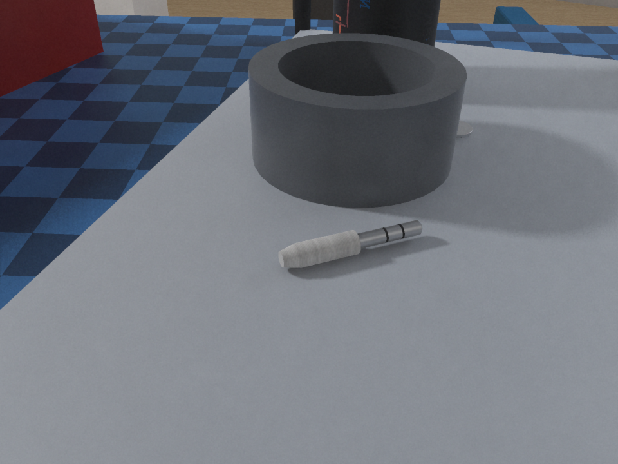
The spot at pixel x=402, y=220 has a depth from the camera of 25.9 cm.
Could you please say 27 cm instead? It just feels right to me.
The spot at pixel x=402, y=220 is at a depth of 25.9 cm.
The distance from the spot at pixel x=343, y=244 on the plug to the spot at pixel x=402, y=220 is 4.1 cm.
